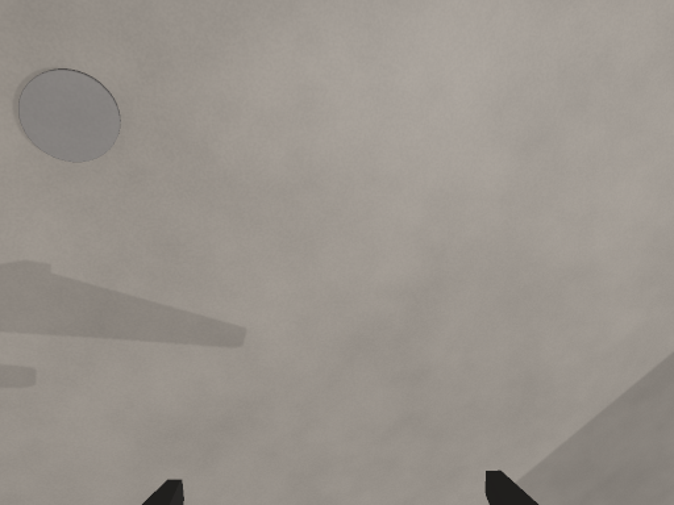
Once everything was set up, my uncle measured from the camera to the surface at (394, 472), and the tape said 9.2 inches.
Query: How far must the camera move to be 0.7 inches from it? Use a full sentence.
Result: Going by the figure you gave, it's 8.5 inches.
